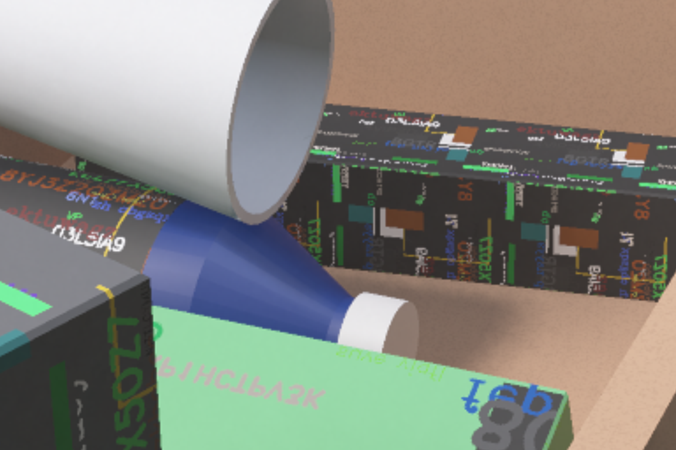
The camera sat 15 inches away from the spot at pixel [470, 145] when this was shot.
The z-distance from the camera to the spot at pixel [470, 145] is 15 inches.
